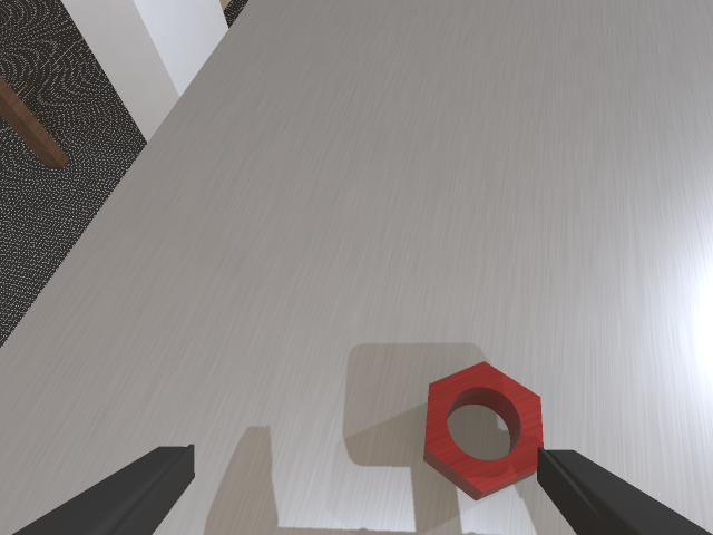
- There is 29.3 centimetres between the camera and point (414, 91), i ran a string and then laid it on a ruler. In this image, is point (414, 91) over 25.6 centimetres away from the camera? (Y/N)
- Y
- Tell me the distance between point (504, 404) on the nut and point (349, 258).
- 9.8 centimetres
